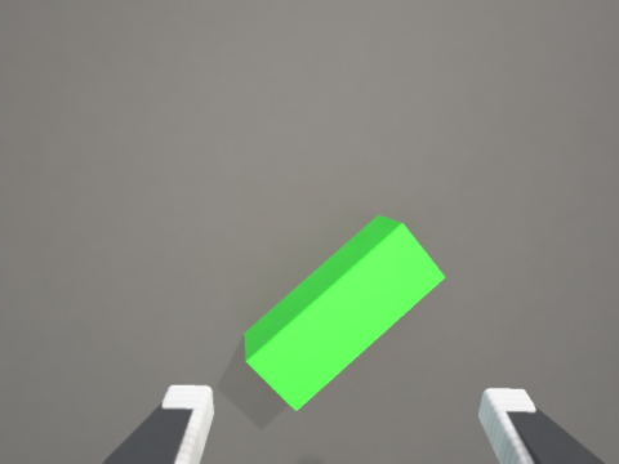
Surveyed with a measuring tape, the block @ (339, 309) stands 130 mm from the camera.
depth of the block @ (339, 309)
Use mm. Seen from the camera, the block @ (339, 309) lies at a depth of 130 mm.
